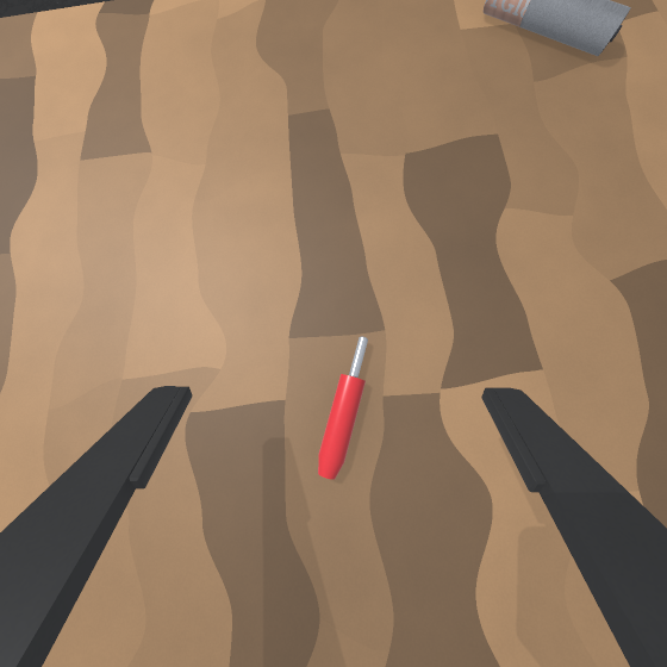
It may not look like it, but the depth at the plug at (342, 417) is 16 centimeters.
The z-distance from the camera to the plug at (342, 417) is 16 centimeters.
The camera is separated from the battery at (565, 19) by 19.9 centimeters.
